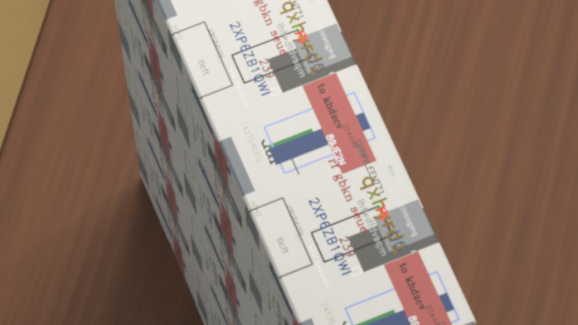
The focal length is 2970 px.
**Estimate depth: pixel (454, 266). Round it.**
Around 1.24 meters.

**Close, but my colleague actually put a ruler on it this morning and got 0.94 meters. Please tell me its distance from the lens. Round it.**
0.94 meters.

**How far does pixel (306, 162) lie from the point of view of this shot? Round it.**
Around 0.71 meters.

